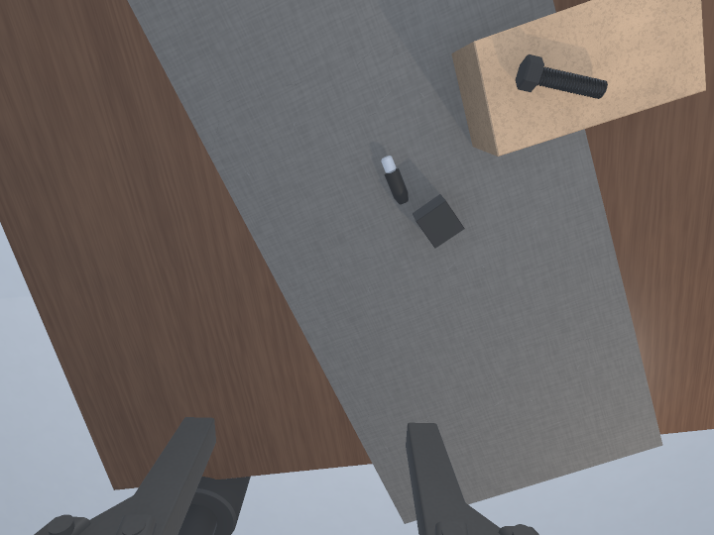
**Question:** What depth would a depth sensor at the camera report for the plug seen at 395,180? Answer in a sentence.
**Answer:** It's roughly 0.39 meters from the lens.

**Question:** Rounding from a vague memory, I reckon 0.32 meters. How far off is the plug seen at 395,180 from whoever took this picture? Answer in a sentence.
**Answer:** The camera is 0.39 meters from the plug seen at 395,180.

